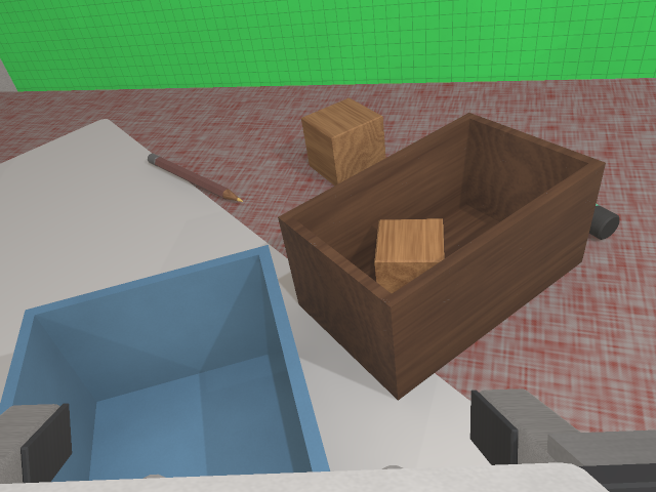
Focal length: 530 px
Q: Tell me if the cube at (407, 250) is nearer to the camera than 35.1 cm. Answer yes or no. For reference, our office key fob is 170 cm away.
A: yes
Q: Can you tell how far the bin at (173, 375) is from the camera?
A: around 28 cm
